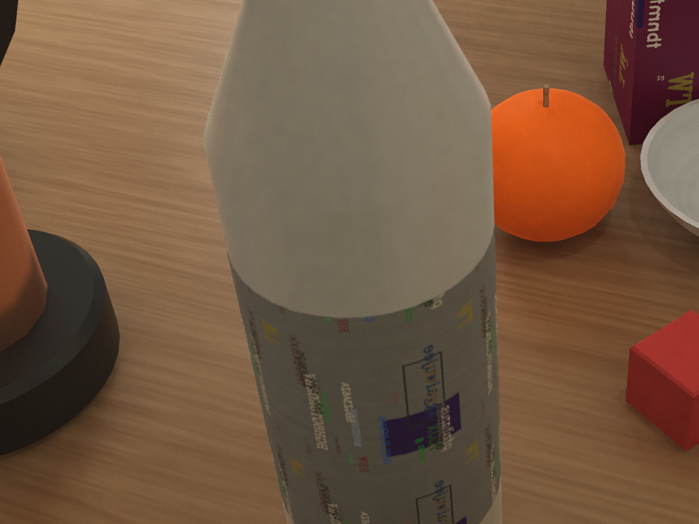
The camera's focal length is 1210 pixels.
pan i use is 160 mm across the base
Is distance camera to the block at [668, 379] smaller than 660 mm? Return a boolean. true
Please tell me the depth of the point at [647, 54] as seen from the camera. 567 mm
